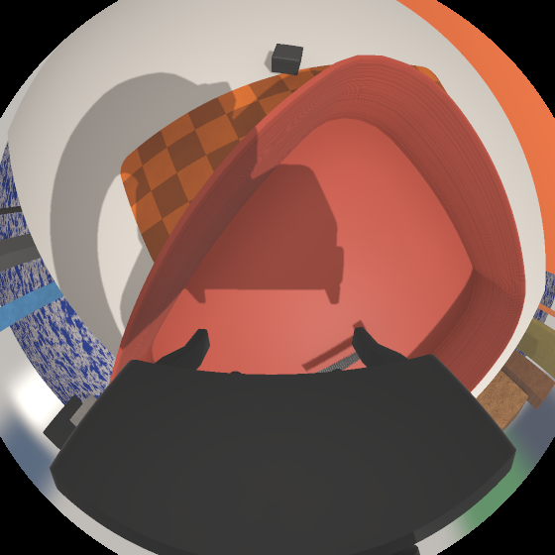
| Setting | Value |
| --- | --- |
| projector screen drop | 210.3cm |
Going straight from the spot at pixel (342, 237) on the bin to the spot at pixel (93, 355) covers 189.5cm.
